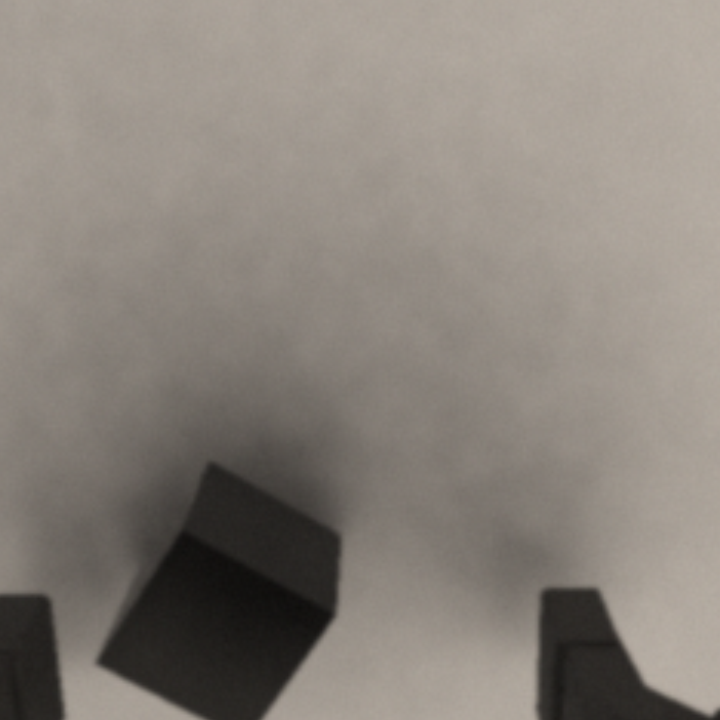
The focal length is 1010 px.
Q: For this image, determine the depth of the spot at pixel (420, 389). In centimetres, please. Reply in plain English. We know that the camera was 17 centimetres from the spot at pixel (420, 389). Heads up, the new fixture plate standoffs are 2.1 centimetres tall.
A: The depth is 17 centimetres.
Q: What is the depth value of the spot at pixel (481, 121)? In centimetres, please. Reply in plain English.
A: The depth is 15.7 centimetres.
